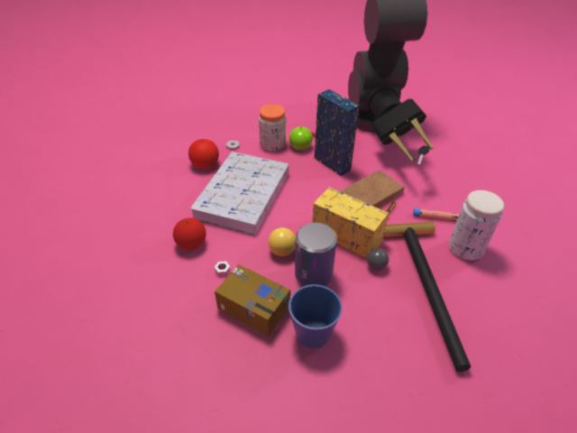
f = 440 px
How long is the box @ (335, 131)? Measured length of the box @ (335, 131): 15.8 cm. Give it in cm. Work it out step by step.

Real span = 15.8 cm (given)
Answer: 15.8 cm
